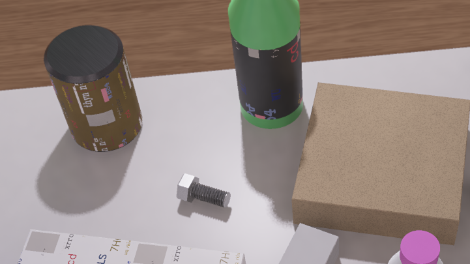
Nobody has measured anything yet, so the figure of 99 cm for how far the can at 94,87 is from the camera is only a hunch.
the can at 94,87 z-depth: 81.3 cm
